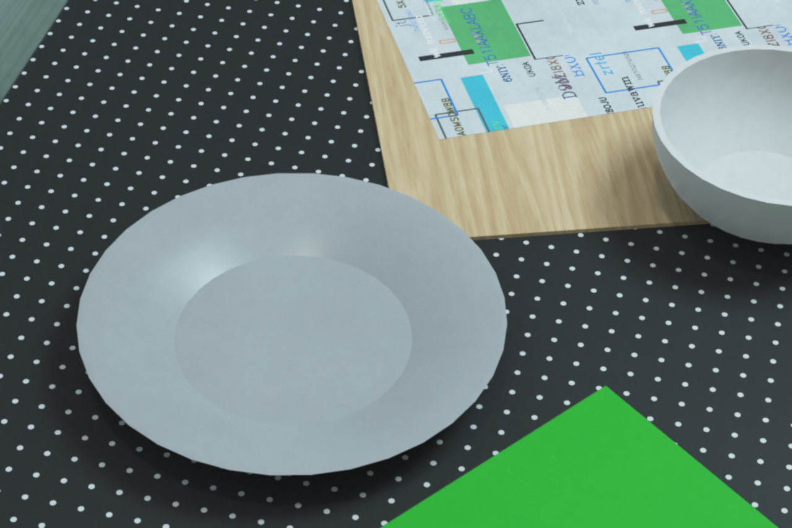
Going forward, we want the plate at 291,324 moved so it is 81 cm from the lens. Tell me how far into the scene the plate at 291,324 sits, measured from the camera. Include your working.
Real span ≈ 15.9 cm
Opposite edges: (77, 323), (507, 323)
Span in pixels = 507 - 77 = 430 px
Focal length ≈ 1820 px
Depth = focal length × real span / span in pixels = 1820 × 15.9 / 430 = 67.3 cm
